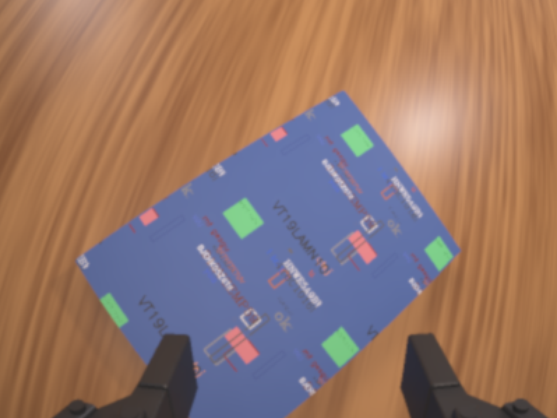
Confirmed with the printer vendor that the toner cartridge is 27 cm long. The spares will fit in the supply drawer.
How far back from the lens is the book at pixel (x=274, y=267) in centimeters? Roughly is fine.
Maybe 20 cm.
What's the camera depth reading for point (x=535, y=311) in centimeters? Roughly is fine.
It's roughly 25 cm from the lens.
